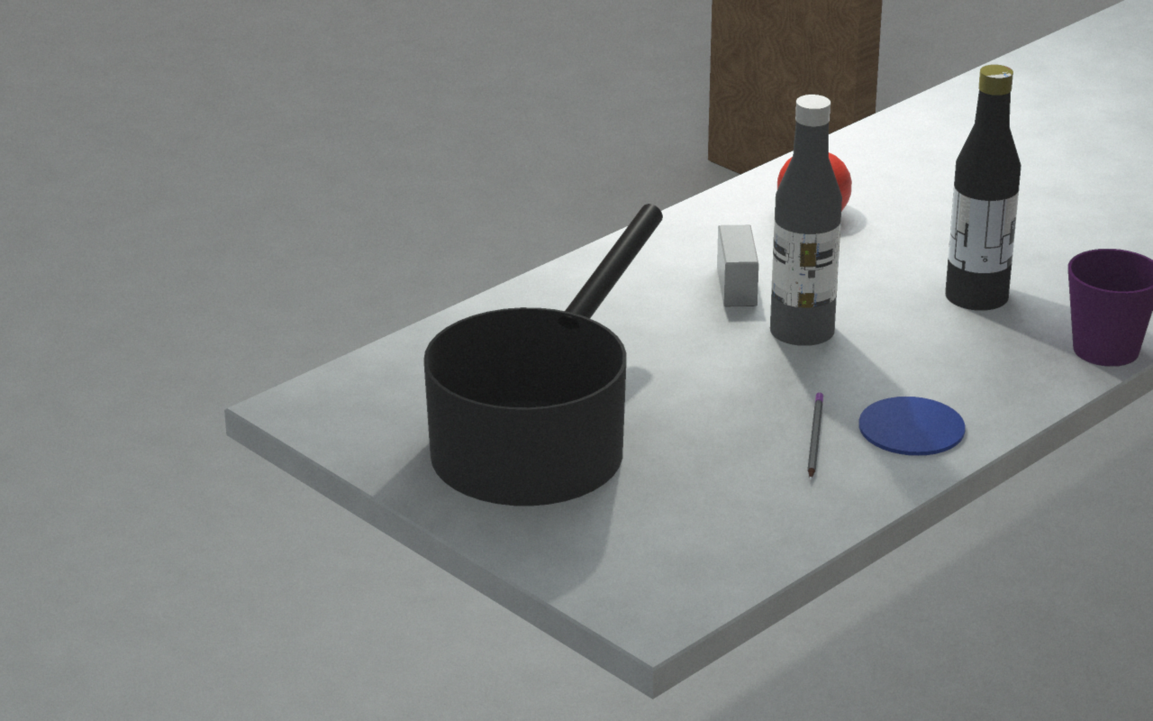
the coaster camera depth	2.19 m.
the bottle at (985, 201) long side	0.24 m.
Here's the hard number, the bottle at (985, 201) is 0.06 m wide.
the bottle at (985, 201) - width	0.06 m.
